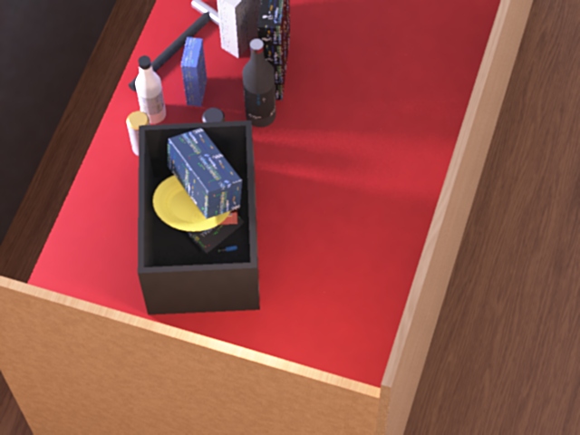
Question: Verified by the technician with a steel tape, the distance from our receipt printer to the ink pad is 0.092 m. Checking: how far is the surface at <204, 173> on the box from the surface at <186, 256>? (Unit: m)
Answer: 0.28 m

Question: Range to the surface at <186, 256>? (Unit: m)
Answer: 3.3 m

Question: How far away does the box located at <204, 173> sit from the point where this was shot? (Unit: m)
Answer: 3.11 m

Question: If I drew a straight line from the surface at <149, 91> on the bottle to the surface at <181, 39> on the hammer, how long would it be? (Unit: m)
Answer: 0.27 m

